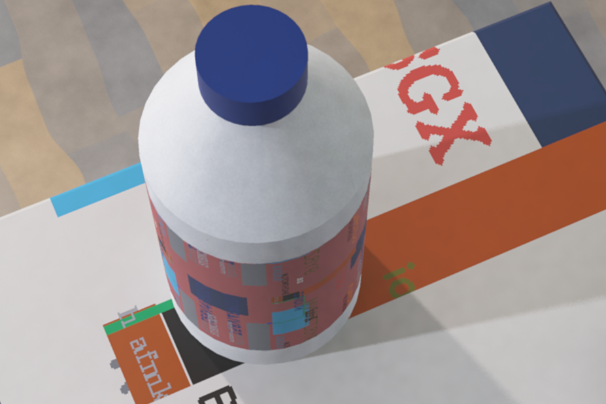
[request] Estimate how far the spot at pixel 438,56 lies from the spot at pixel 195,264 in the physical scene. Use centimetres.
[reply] About 16.5 centimeters.
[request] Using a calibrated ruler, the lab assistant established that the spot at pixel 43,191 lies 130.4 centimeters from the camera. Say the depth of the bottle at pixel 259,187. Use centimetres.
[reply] The depth is 40.3 centimeters.
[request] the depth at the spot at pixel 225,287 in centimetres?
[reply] The camera is 44.7 centimeters from the spot at pixel 225,287.
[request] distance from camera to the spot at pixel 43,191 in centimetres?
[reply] It's 130.4 centimeters.
